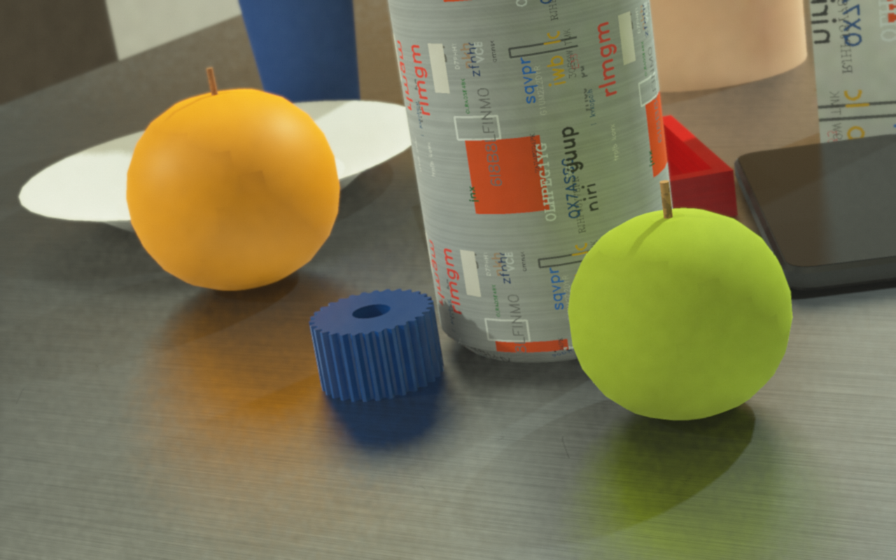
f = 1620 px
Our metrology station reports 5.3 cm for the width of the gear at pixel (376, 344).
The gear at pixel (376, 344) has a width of 5.3 cm.
